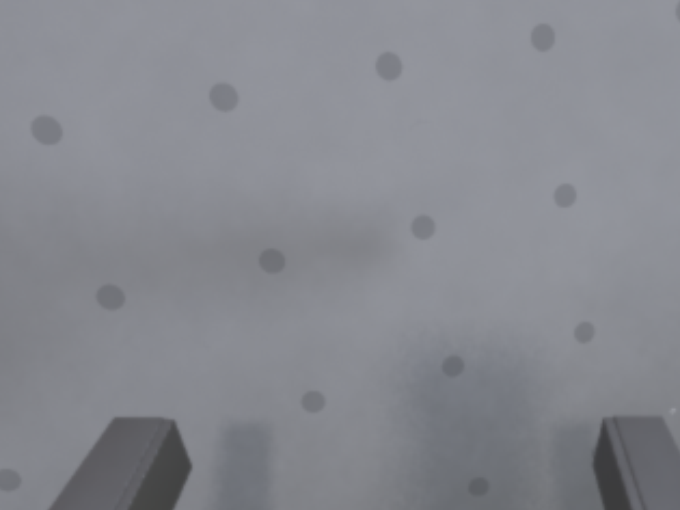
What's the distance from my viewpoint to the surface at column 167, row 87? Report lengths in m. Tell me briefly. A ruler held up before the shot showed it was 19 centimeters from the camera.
0.19 m, as you mentioned.

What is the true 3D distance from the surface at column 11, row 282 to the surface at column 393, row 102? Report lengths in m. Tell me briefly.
0.128 m

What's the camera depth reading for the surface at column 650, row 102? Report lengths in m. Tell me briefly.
The depth is 0.187 m.

